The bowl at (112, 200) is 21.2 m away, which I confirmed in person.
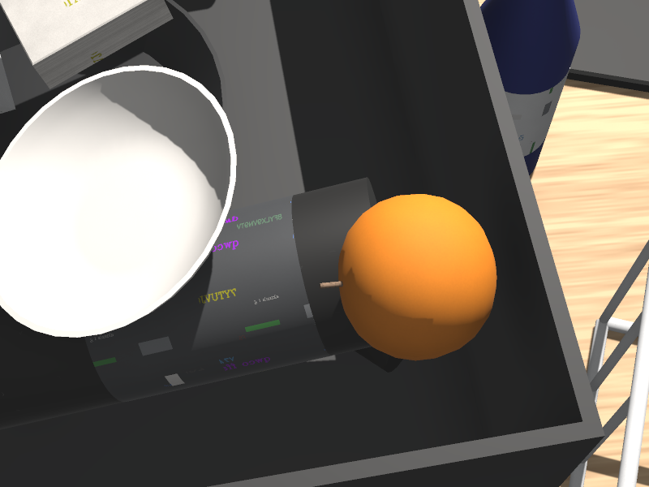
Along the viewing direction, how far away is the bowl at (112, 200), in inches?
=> That 21.2 m doesn't fit this picture. I'd estimate 21.2 in.
